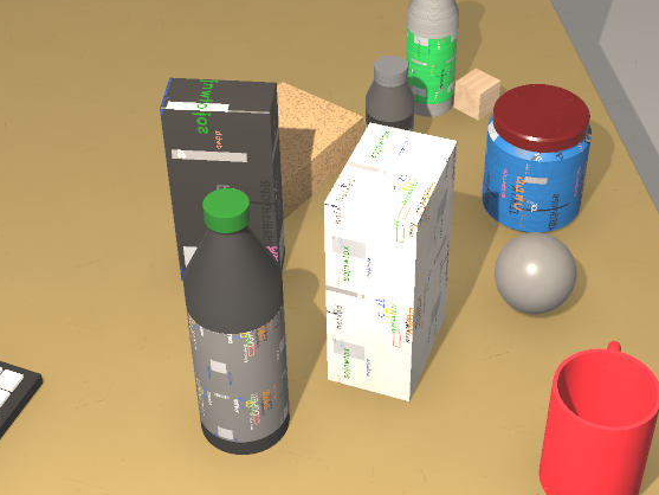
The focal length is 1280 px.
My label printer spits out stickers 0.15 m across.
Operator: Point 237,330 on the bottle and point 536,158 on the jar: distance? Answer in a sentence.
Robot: Measured point to point, point 237,330 on the bottle and point 536,158 on the jar are 0.338 m apart.
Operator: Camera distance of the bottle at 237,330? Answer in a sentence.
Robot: The range from the camera to the bottle at 237,330 is 0.865 m.
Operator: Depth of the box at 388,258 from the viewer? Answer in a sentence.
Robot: Along the camera's viewing axis, the box at 388,258 is 0.897 m out.
